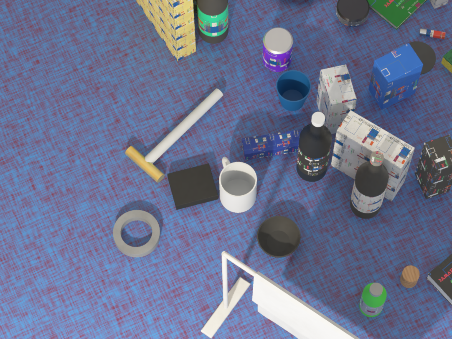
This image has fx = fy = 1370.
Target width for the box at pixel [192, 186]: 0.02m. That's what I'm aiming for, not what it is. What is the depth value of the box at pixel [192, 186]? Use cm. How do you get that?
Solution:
Physical span ≈ 10.5 cm
Edges: (171, 191), (213, 181)
Span in pixels = sqrt((213 - 171)^2 + (191 - 181)^2) = 43 px
Distance = focal length * physical span / span in pixels = 1370 * 10.5 / 43 = 334.5 cm
